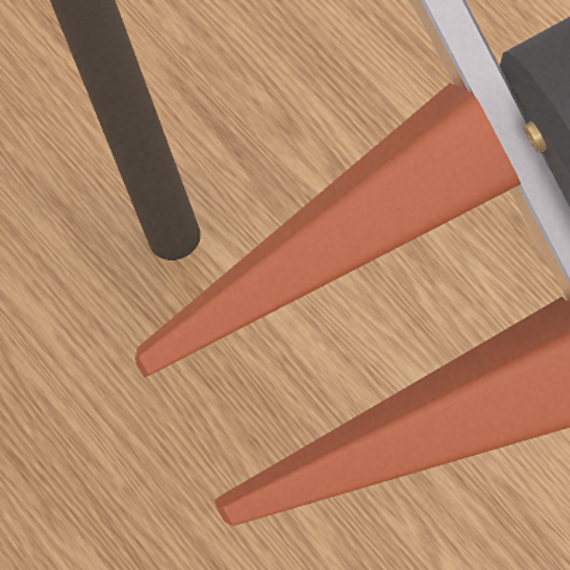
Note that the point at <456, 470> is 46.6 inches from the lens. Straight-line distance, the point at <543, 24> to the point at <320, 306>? 7.4 inches
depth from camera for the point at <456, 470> 46.6 inches
